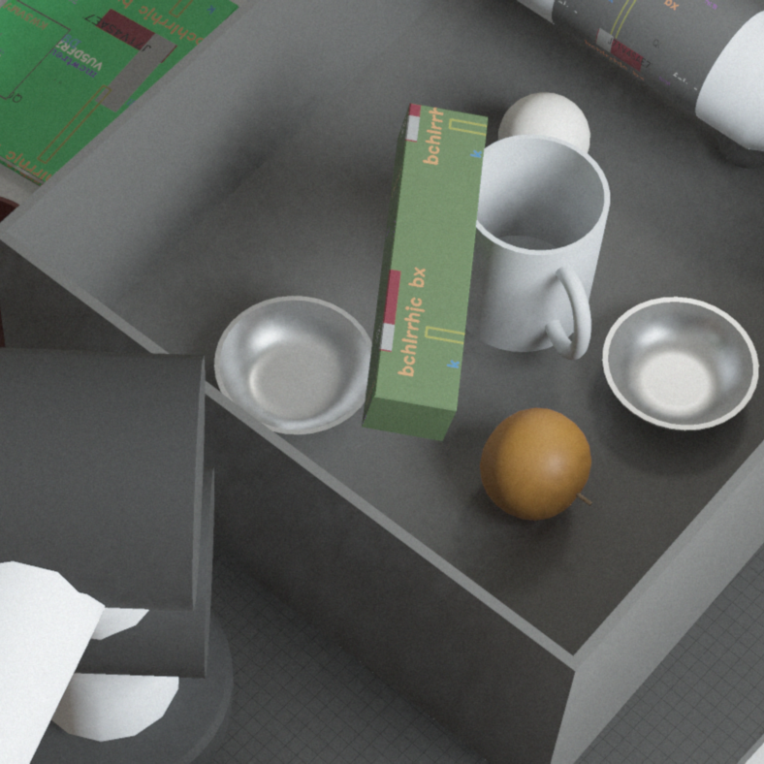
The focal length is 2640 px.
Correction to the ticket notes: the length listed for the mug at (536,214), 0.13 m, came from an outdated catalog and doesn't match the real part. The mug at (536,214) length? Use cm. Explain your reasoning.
Distance from the camera ≈ 157.4 cm
Endpoints: (528, 350), (551, 136)
Apparent size = sqrt((551 - 528)^2 + (350 - 136)^2) = 215 px
Physical size = distance from the camera * apparent size / focal length = 157.4 * 215 / 2640 = 12.8 cm
